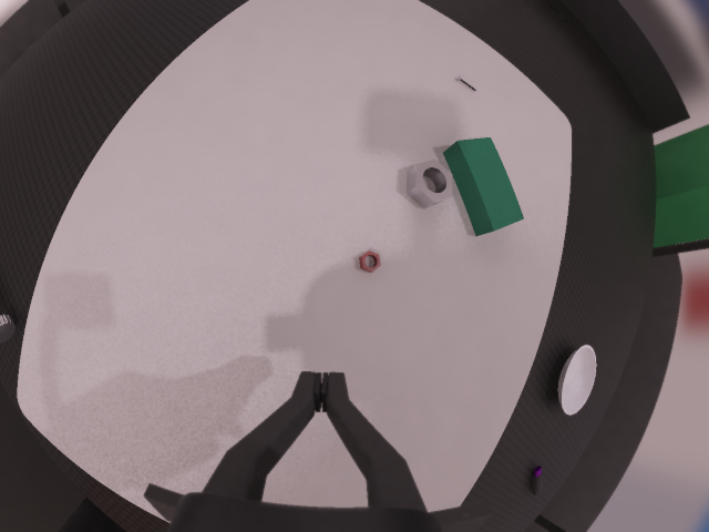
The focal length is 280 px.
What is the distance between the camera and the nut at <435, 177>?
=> Roughly 21.2 cm
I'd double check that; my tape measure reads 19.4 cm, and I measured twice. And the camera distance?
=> 19.4 cm
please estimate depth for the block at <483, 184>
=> Roughly 18.7 cm
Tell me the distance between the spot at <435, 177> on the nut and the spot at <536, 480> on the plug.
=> Roughly 33.3 cm
